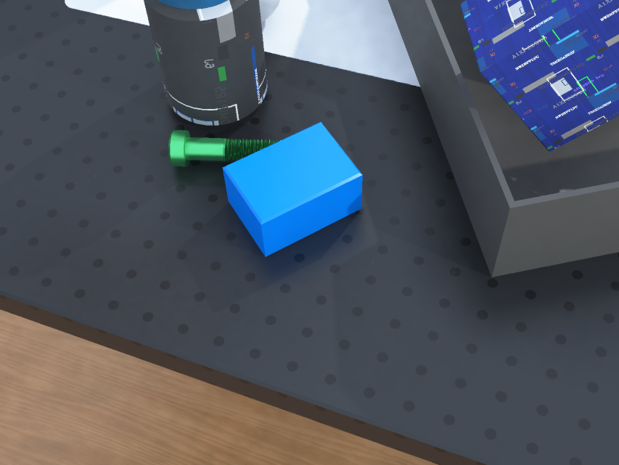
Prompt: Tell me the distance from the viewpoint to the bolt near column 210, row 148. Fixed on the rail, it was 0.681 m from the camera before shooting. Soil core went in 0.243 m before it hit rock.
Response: 0.681 m

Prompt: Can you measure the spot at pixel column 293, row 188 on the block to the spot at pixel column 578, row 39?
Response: 0.211 m

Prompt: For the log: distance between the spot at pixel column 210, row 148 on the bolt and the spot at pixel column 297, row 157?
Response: 0.077 m

